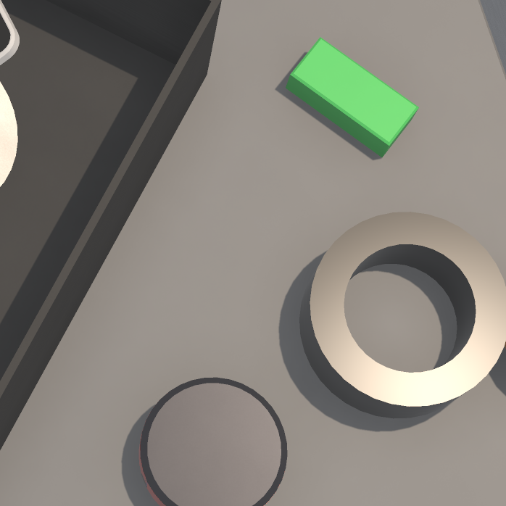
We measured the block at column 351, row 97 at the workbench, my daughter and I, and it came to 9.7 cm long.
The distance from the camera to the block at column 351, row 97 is 122.4 cm.
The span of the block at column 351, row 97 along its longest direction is 9.7 cm.
